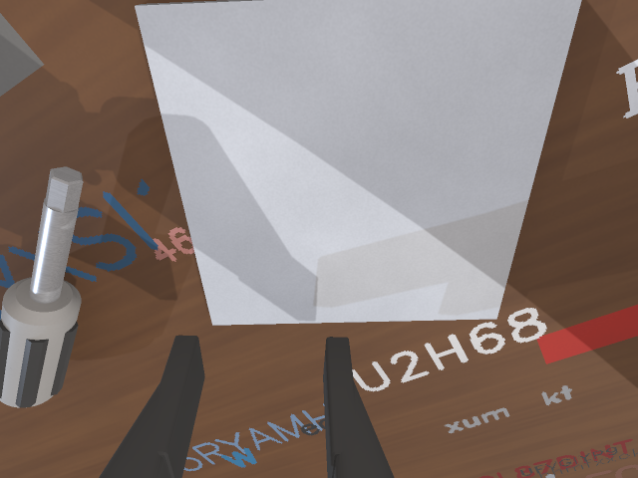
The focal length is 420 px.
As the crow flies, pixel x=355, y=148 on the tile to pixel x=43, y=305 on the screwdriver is 0.11 metres.
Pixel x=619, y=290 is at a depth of 0.152 metres.
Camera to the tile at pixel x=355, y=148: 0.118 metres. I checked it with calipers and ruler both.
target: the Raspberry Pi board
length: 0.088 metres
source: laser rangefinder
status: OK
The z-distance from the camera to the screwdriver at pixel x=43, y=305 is 0.135 metres.
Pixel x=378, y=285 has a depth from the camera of 0.145 metres.
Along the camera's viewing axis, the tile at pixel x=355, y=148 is 0.118 metres out.
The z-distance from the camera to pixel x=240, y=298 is 0.149 metres.
